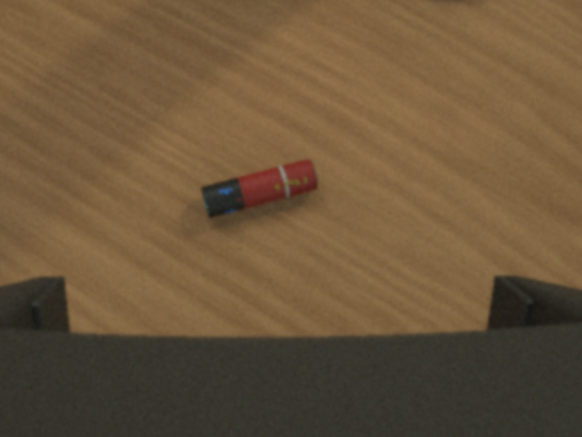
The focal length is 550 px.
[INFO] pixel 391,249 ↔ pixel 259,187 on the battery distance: 6.6 cm.
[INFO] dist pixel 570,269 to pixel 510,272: 3.6 cm.
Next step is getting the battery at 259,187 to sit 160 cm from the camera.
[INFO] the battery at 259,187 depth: 23.6 cm.
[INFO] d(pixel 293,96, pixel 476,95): 9.6 cm.
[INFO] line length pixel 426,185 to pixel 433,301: 5.4 cm.
